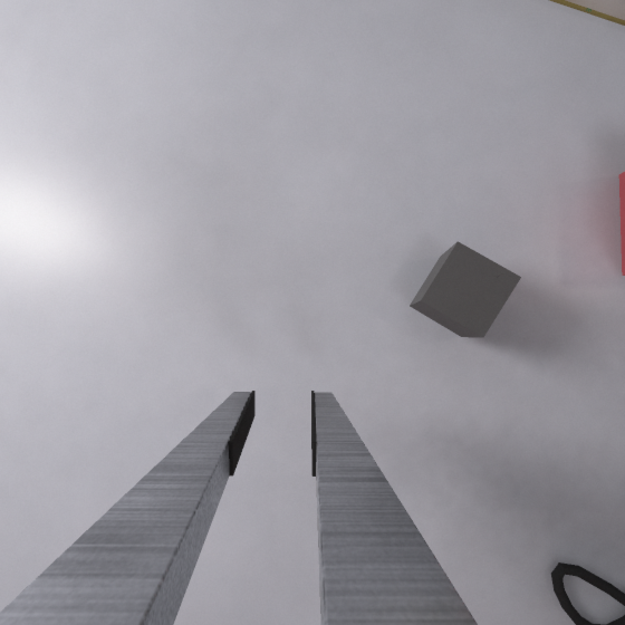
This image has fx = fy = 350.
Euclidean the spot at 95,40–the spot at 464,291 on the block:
0.247 meters
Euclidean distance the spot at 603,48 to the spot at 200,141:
0.209 meters
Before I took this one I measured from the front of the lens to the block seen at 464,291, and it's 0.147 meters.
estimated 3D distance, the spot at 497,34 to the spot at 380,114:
0.071 meters
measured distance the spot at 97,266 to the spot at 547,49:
0.26 meters
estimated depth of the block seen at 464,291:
0.147 meters
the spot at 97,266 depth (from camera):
0.197 meters
